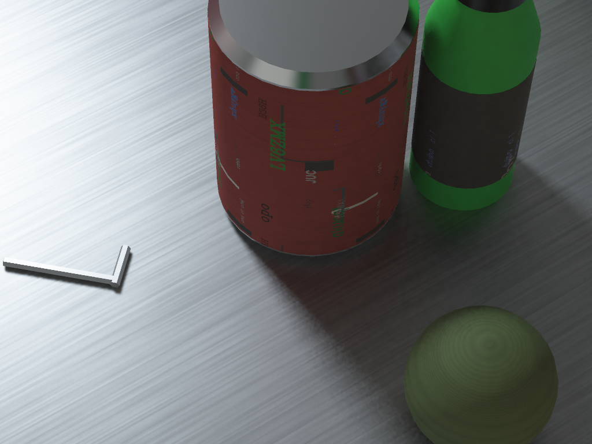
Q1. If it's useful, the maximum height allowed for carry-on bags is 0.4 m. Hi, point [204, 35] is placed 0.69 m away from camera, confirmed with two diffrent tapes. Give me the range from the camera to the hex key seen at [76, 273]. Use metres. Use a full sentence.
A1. The camera sees the hex key seen at [76, 273] at a depth of 0.62 m.

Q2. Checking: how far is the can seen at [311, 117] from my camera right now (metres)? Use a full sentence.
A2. The can seen at [311, 117] sits 0.55 m from the camera.

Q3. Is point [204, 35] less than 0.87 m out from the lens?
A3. yes

